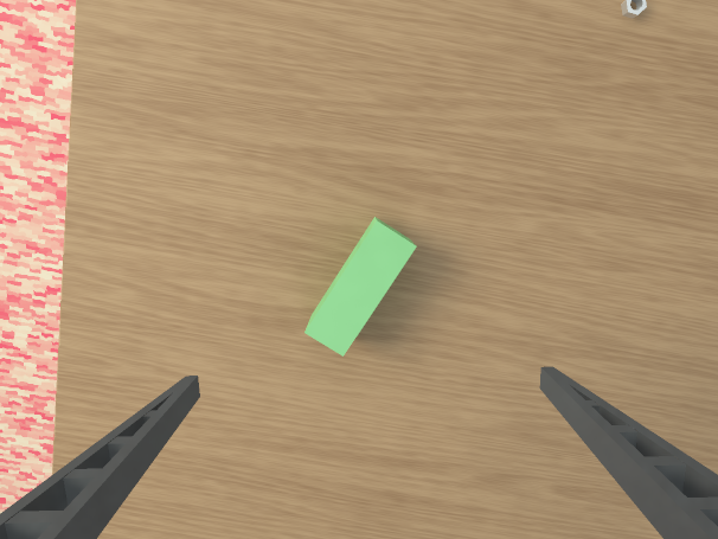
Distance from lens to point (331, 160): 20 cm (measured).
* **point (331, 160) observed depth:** 20 cm.
